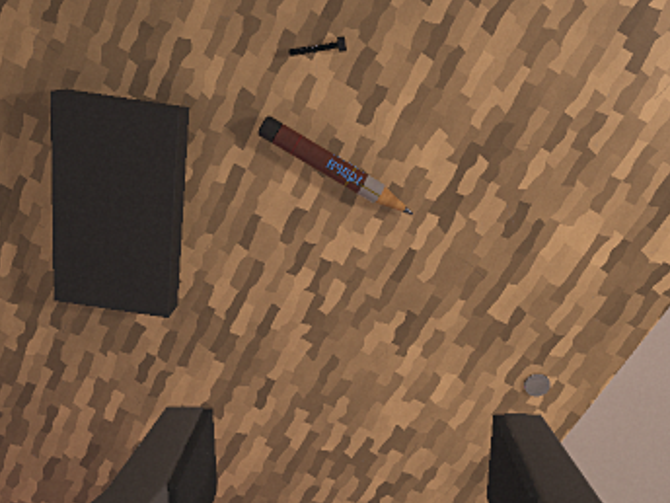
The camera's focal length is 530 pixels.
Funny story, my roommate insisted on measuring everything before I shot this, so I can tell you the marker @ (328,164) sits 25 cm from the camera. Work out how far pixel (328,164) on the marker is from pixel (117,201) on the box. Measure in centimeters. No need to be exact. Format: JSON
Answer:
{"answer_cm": 10}
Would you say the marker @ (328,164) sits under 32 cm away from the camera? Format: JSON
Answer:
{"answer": true}
